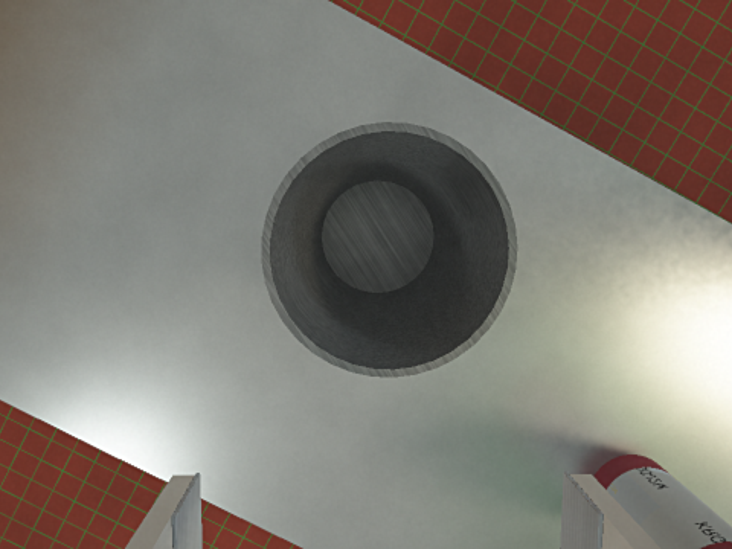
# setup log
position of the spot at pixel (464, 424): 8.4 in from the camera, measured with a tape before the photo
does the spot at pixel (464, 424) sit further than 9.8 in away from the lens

No.

